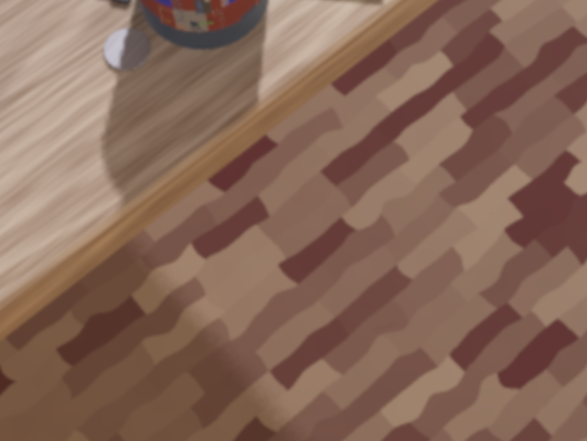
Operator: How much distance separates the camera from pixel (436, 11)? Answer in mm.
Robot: 1477 mm
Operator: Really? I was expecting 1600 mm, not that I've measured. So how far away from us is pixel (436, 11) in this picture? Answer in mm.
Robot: 1477 mm
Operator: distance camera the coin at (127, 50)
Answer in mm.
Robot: 517 mm
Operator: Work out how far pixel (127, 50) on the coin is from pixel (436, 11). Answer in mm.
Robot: 1000 mm
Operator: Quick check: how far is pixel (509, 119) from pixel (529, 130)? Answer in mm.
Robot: 25 mm
